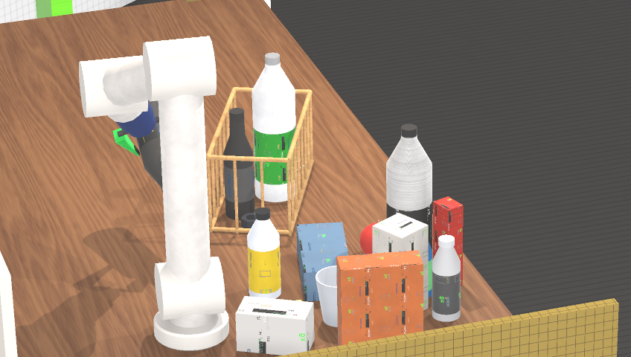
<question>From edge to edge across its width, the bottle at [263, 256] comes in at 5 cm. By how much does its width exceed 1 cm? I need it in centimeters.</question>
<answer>That would be 4 cm.</answer>
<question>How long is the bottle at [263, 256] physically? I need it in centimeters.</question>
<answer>It's 15 cm long.</answer>
